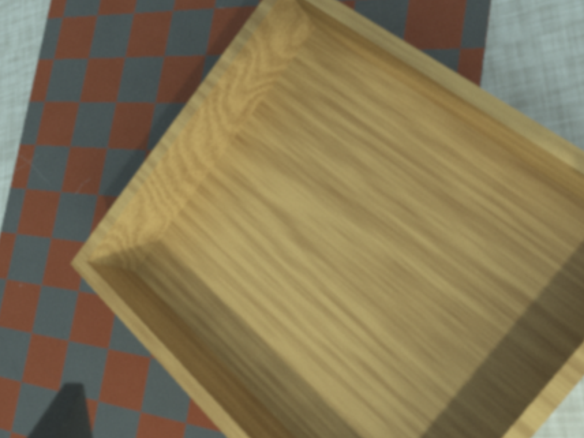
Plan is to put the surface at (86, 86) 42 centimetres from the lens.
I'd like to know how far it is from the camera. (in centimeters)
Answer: 35.5
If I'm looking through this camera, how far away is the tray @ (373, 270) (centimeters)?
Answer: 26.5
